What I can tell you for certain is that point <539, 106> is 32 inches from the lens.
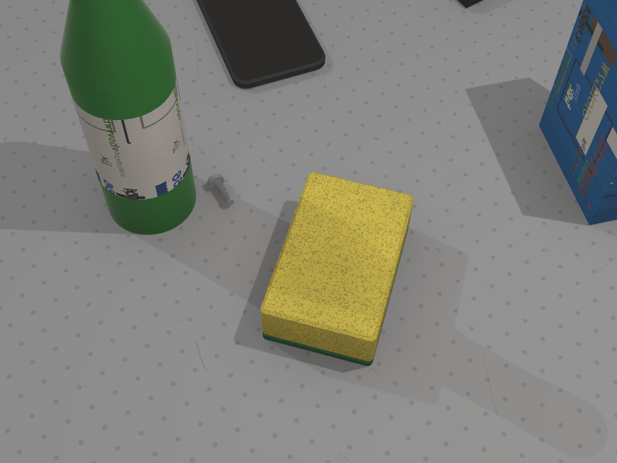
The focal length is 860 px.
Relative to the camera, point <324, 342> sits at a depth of 25.6 inches.
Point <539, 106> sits 32 inches from the camera.
